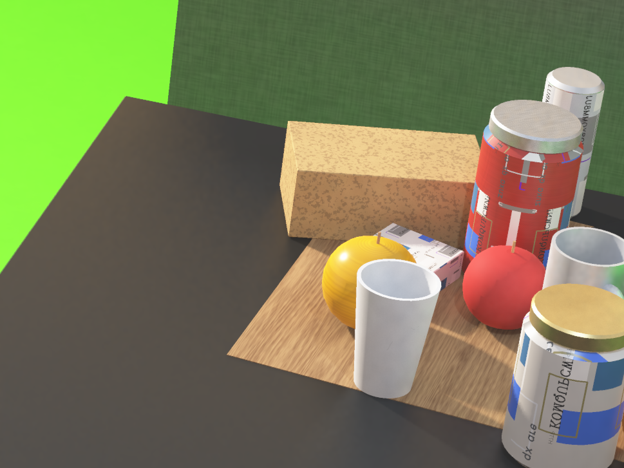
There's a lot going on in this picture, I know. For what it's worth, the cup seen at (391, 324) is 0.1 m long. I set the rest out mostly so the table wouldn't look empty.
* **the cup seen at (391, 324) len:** 0.1 m
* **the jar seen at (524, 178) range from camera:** 1.9 m
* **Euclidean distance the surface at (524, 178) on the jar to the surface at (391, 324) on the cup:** 0.2 m
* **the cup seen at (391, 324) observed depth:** 1.7 m
